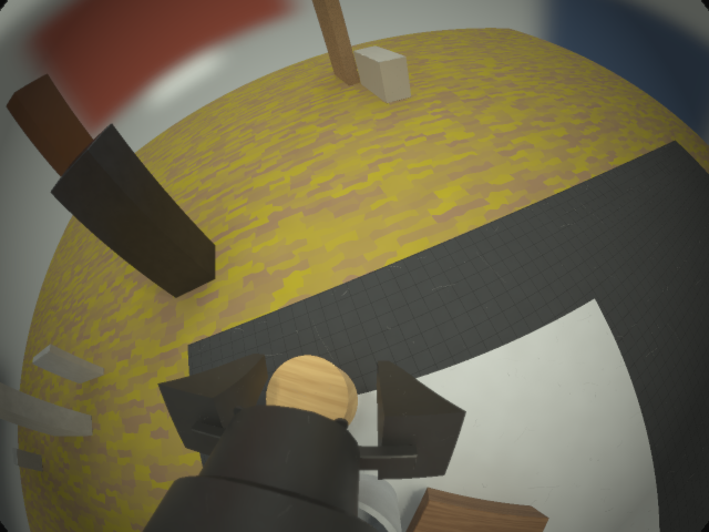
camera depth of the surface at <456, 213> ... 110.3 cm.
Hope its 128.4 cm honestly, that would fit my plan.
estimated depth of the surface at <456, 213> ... 110.3 cm.
